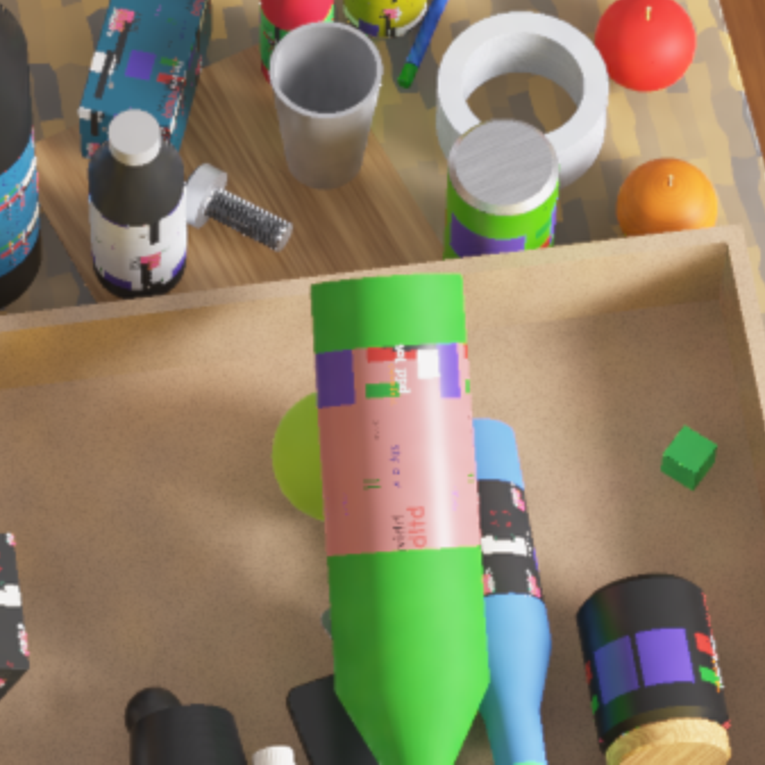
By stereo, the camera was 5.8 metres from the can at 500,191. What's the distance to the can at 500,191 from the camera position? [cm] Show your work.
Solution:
Depth ≈ 580.0 cm (your figure)
No estimate is needed, so the answer is 580.0 cm.
